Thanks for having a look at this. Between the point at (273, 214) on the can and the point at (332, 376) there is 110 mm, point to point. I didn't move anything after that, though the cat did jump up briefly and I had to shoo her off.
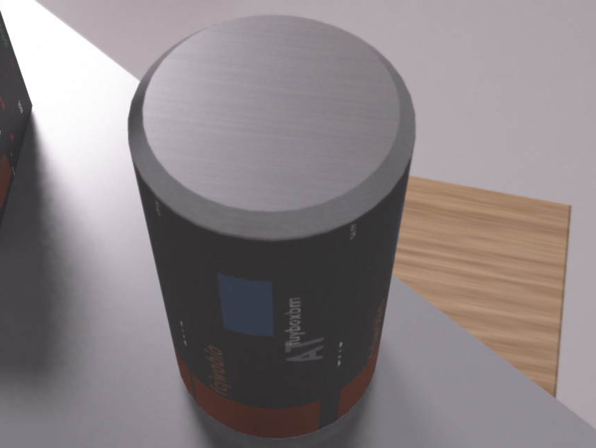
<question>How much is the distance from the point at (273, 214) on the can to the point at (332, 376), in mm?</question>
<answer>110 mm</answer>
